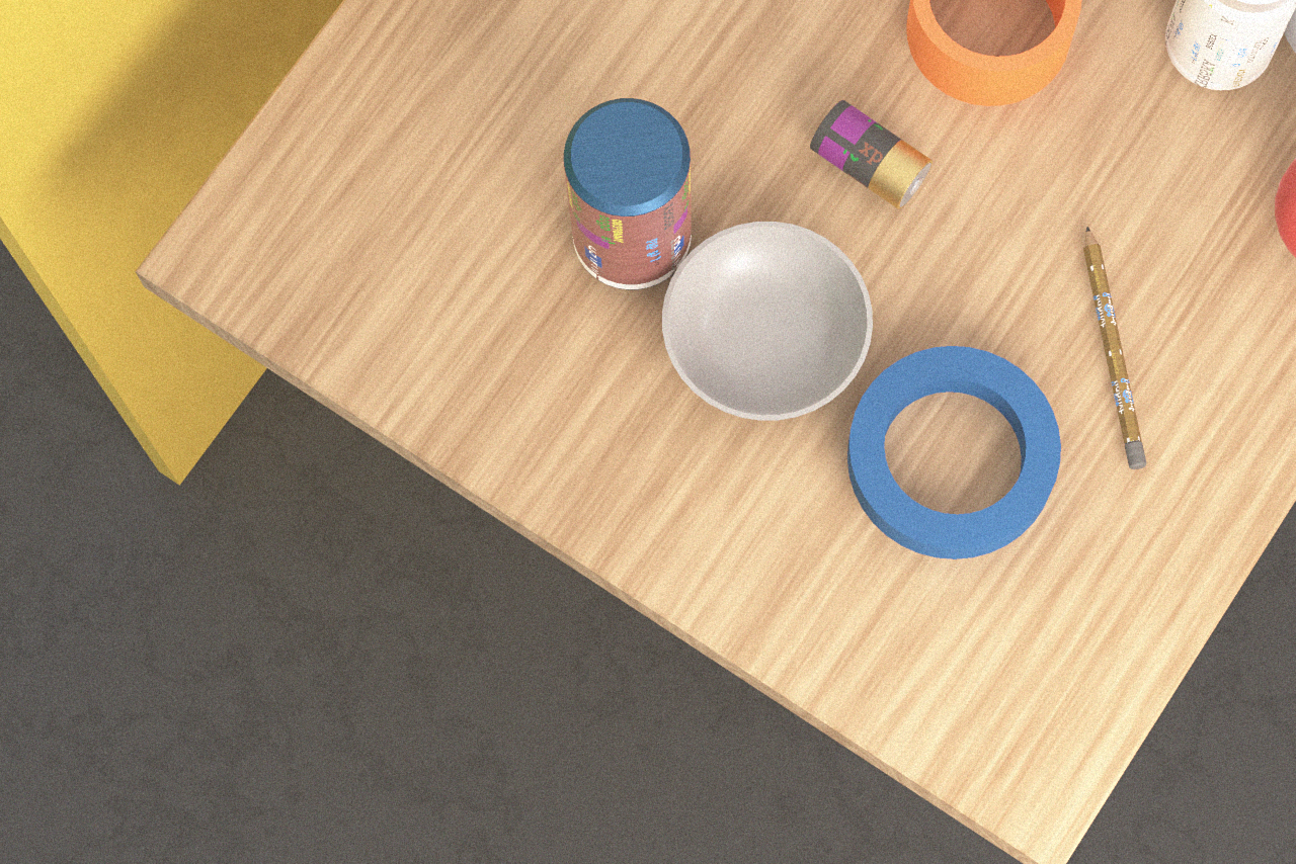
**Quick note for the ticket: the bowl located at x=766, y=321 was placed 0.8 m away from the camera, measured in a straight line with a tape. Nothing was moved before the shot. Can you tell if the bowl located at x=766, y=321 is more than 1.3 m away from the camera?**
no

